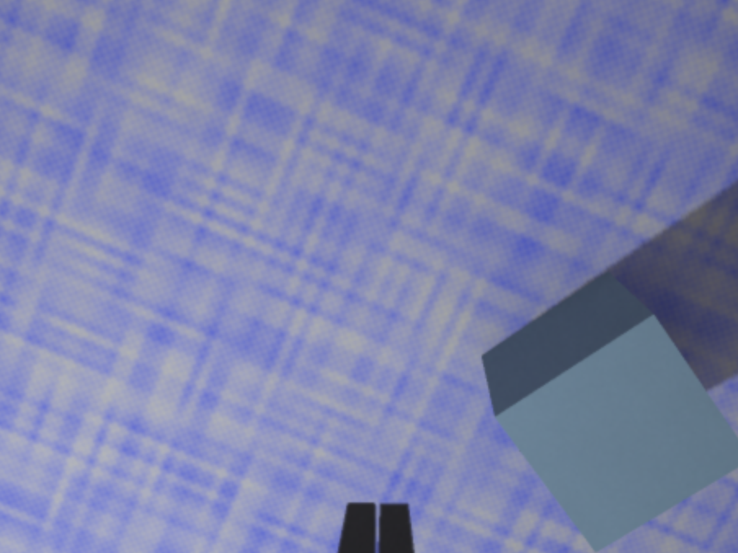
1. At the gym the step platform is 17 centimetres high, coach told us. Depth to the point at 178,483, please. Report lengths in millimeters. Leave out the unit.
256
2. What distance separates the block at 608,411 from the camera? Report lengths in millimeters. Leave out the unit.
189
